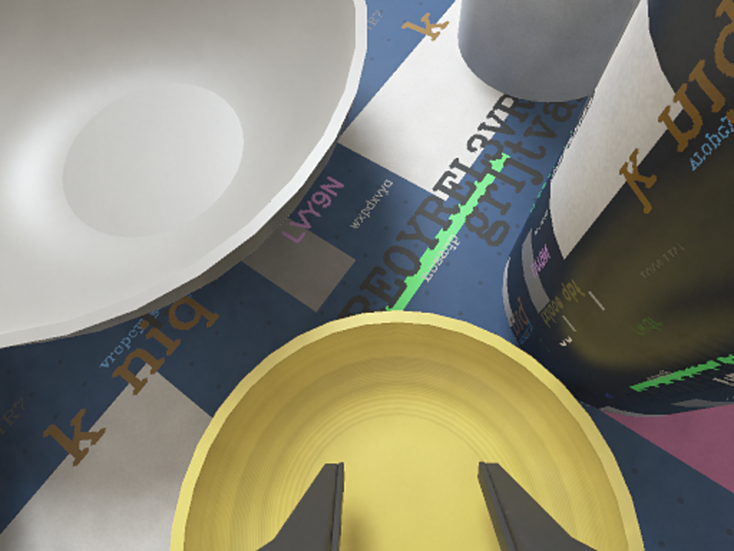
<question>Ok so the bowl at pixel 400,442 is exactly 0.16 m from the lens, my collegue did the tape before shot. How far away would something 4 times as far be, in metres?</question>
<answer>0.64 m</answer>
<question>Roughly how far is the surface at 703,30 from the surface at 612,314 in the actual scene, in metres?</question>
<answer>about 0.06 m</answer>
